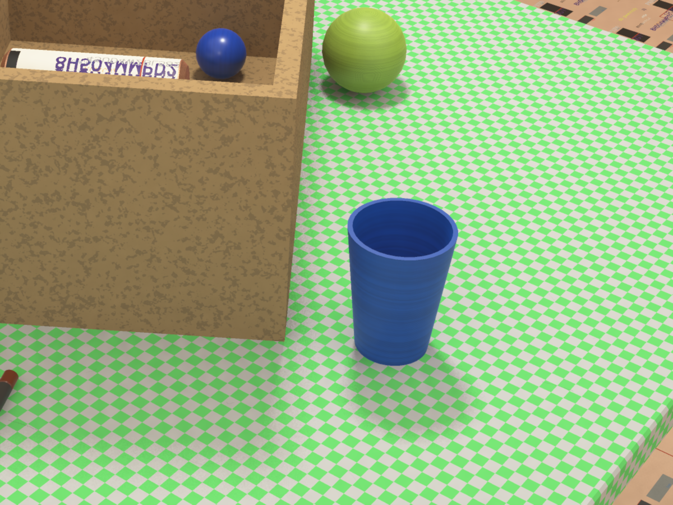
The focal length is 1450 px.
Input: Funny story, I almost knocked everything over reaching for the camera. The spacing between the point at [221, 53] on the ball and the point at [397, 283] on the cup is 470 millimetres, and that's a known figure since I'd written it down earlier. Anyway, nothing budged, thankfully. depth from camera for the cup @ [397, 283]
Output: Around 1081 millimetres.
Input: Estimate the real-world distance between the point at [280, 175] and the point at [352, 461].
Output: Around 215 millimetres.
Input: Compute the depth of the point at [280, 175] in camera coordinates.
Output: Around 1067 millimetres.
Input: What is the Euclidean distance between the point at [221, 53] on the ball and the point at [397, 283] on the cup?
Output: 470 millimetres.
